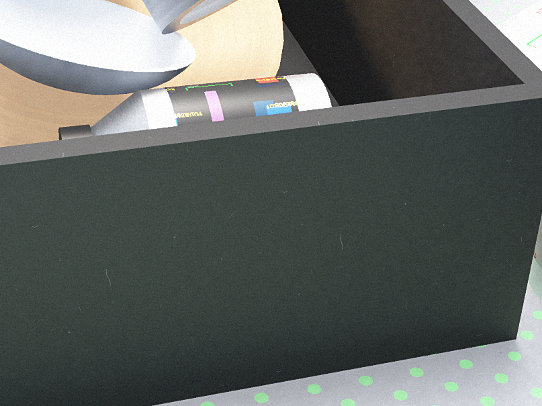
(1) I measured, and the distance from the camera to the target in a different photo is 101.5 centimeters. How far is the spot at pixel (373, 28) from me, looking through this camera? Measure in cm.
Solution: Around 54.1 centimeters.
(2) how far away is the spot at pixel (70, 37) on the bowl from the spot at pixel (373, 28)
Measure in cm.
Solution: 15.3 centimeters
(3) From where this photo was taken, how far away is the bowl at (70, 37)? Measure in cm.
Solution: Close to 52.3 centimeters.
